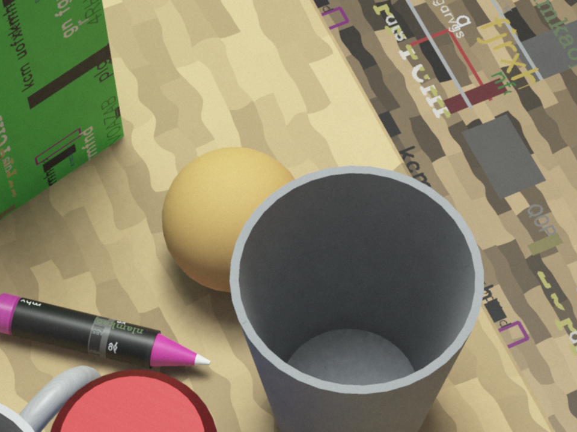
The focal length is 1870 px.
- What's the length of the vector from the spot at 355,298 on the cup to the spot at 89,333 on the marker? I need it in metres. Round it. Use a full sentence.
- In the real scene, the spot at 355,298 on the cup and the spot at 89,333 on the marker are separated by 0.1 metres, point to point.
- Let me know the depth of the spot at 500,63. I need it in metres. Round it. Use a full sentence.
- The spot at 500,63 sits 1.69 metres from the camera.
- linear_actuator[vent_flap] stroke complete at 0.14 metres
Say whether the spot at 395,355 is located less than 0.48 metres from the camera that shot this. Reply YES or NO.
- NO
